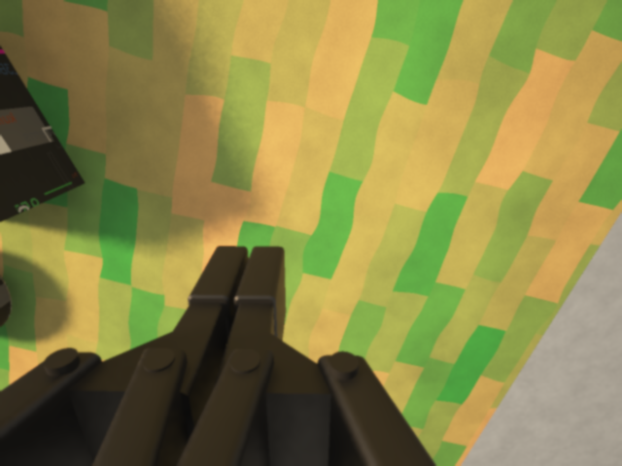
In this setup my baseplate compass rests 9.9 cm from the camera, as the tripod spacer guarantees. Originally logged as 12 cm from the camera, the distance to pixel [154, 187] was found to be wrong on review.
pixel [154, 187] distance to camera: 25.8 cm
